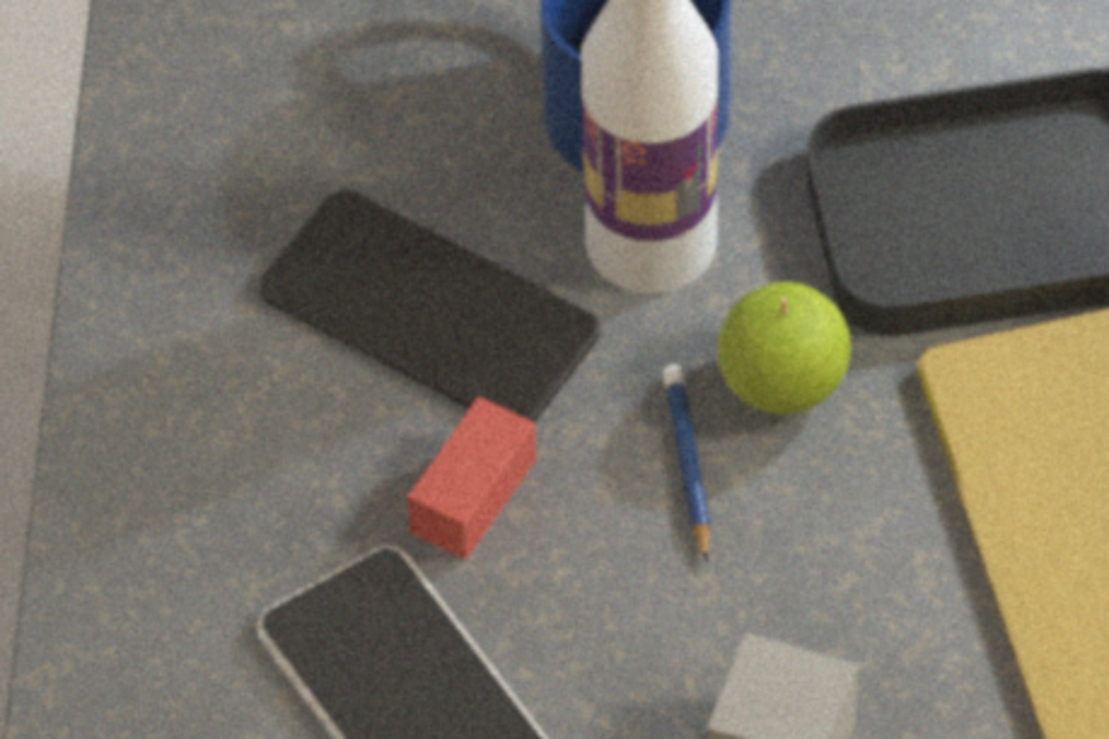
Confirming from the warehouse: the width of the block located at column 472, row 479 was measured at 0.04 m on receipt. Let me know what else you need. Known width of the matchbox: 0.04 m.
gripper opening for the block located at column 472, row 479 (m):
0.04
